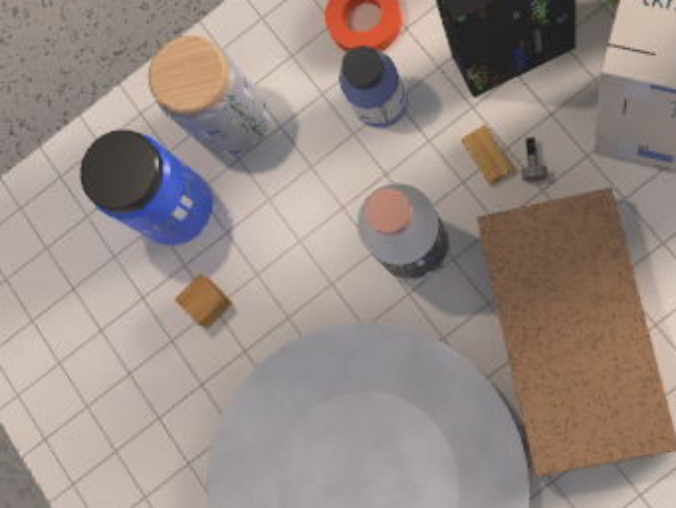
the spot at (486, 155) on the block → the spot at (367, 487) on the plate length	0.27 m
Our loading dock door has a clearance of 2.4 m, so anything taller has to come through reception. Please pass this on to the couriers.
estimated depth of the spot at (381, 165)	0.98 m
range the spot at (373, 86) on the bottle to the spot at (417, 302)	0.17 m
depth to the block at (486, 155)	0.95 m
